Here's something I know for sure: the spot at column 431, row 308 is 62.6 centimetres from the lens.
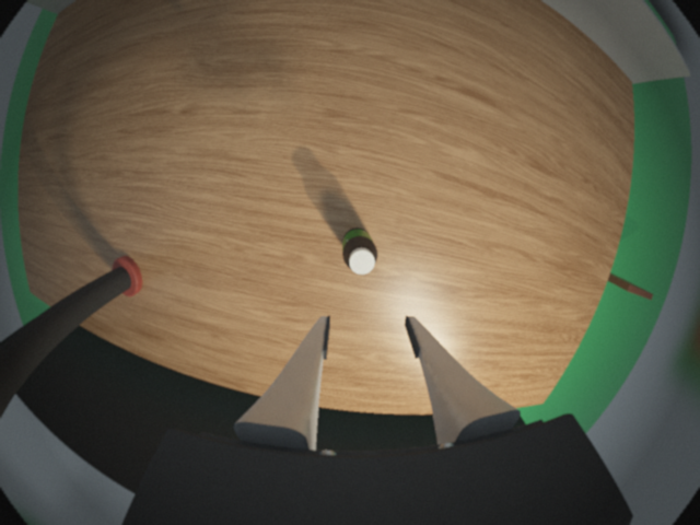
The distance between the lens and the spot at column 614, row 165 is 50.6 centimetres.
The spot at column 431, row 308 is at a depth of 62.6 centimetres.
